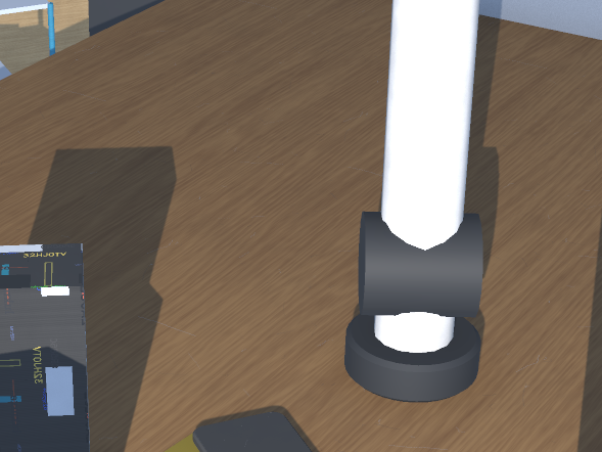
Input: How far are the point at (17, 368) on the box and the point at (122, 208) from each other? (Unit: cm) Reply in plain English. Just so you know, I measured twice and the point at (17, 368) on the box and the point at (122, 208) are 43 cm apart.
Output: The point at (17, 368) on the box and the point at (122, 208) are 43 cm apart.
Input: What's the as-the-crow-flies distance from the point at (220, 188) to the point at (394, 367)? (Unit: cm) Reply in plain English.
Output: Between the point at (220, 188) and the point at (394, 367), the distance is 35.4 cm.
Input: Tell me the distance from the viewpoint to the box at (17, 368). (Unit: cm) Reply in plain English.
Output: Along the camera's viewing axis, the box at (17, 368) is 94.7 cm out.
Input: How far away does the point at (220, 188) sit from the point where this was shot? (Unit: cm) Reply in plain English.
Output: The point at (220, 188) has a depth from the camera of 140.5 cm.
